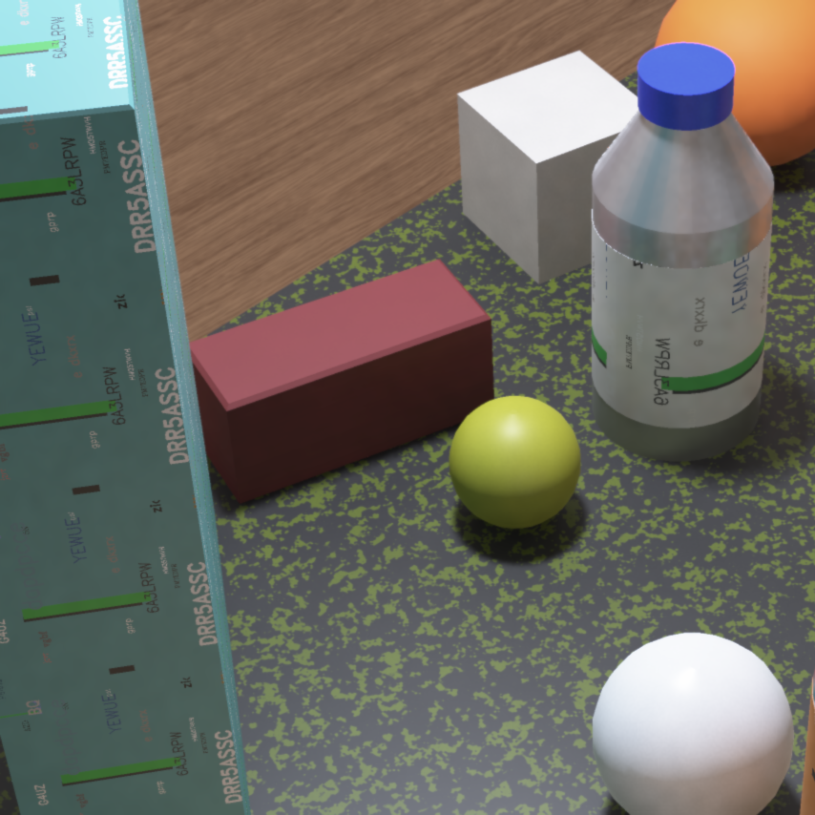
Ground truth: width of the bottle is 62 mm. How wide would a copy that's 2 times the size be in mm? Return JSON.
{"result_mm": 124}
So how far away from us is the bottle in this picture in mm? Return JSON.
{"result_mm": 774}
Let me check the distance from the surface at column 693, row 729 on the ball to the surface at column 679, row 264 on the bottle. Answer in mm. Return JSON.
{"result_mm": 181}
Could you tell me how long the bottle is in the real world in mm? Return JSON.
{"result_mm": 156}
